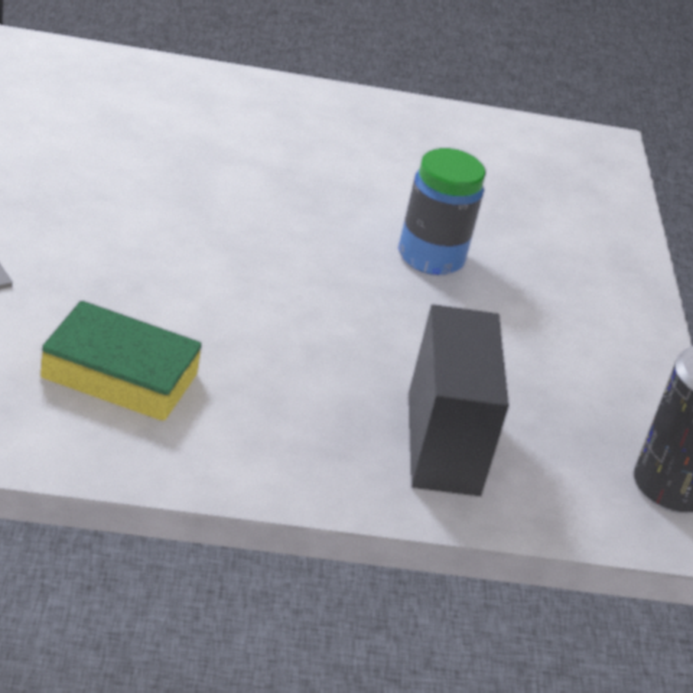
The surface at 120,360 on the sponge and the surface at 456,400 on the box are 0.258 metres apart.
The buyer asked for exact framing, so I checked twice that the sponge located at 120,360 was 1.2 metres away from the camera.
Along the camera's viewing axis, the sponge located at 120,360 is 1.2 metres out.
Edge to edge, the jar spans 0.063 metres.
